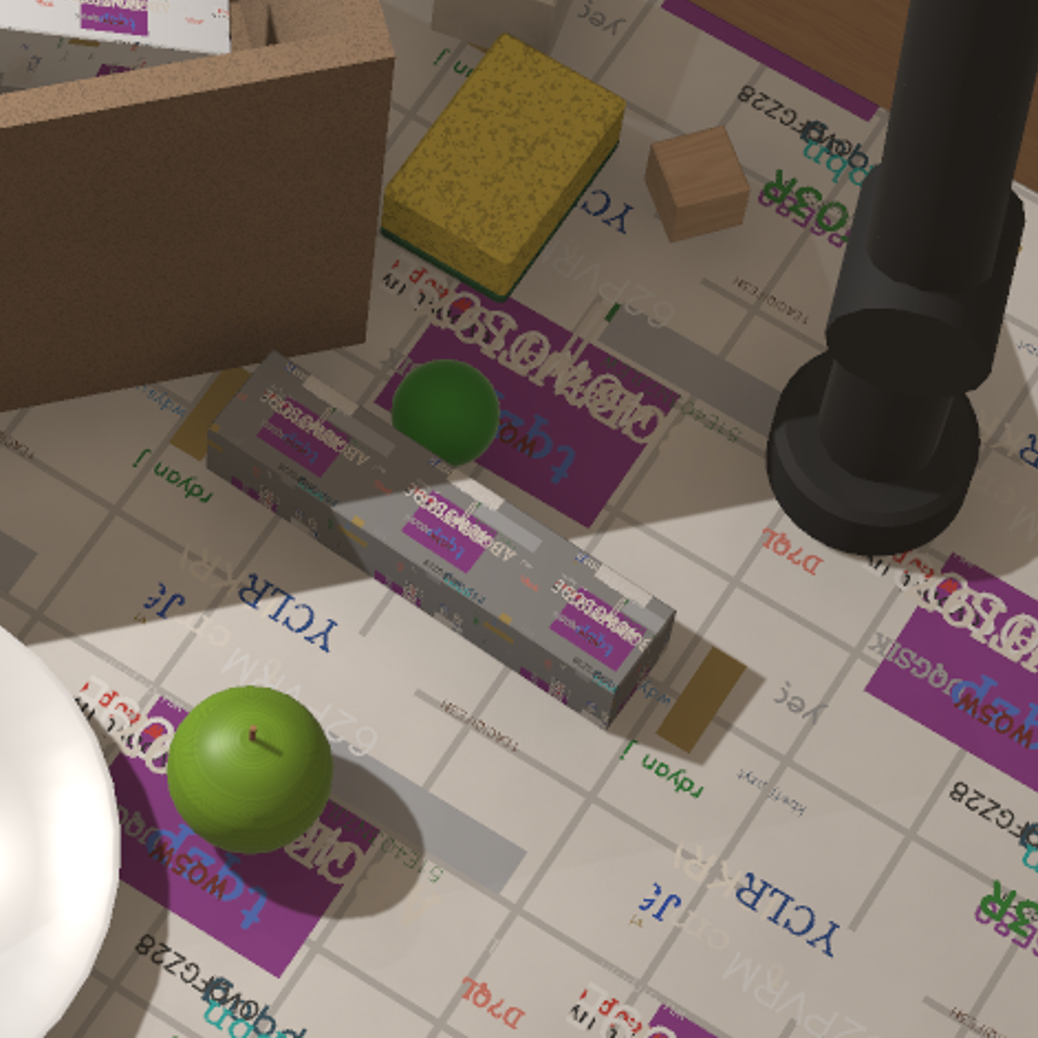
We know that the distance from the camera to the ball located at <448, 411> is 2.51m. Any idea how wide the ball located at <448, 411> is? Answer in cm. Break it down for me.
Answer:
Depth = 251.0 cm, as given
Endpoints: (404, 377), (492, 436)
Size in pixels = √((492 - 404)² + (436 - 377)²) = 106 px
Focal length ≈ 4830 px
True size = depth × size in pixels / focal length = 251.0 × 106 / 4830 = 5.5 cm
